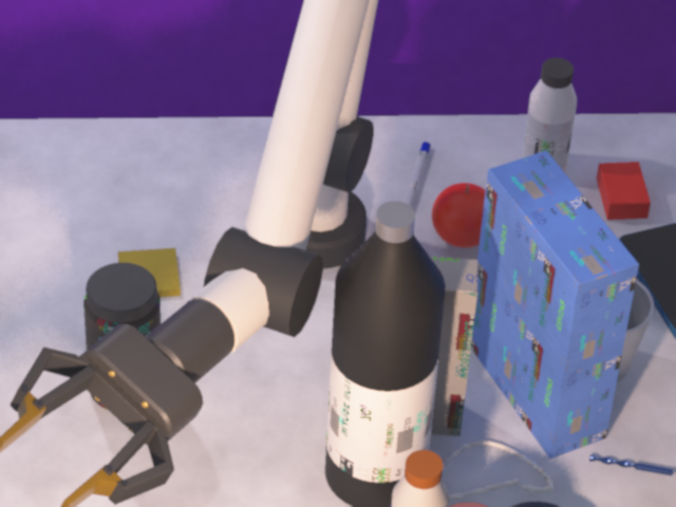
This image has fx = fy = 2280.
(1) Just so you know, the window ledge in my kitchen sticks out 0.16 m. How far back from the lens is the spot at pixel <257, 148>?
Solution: 2.25 m.
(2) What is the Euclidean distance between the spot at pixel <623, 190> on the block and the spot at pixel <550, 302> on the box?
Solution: 0.34 m.
